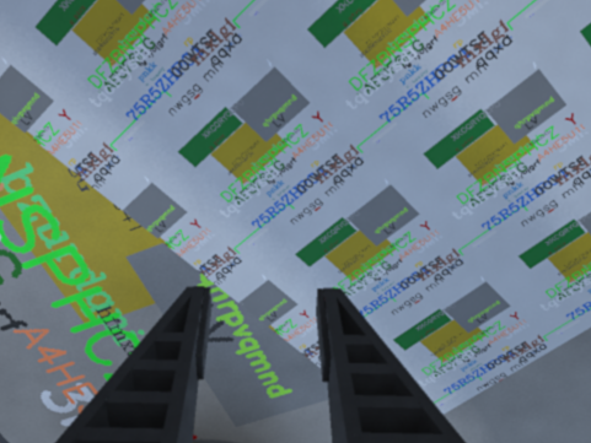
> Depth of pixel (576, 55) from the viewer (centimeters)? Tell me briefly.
The range from the camera to pixel (576, 55) is 20.6 centimeters.
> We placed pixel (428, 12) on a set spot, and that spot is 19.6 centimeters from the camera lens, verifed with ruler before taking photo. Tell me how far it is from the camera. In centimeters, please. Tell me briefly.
Pixel (428, 12) has a depth from the camera of 19.6 centimeters.
